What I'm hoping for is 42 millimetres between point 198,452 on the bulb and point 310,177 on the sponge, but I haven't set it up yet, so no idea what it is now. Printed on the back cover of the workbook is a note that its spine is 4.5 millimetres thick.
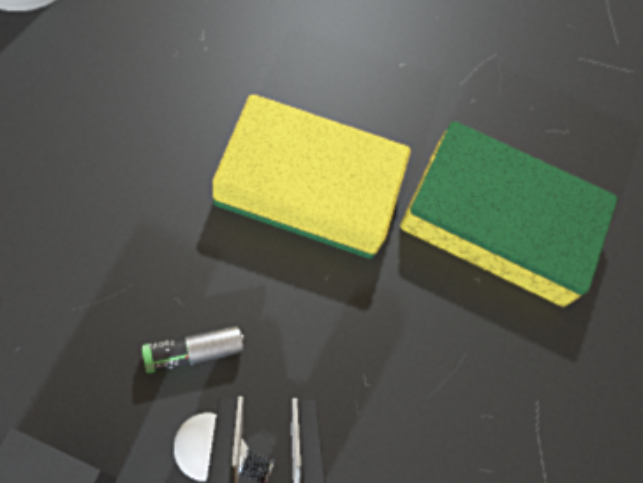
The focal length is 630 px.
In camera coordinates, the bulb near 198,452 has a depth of 277 millimetres.
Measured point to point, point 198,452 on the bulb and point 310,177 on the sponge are 157 millimetres apart.
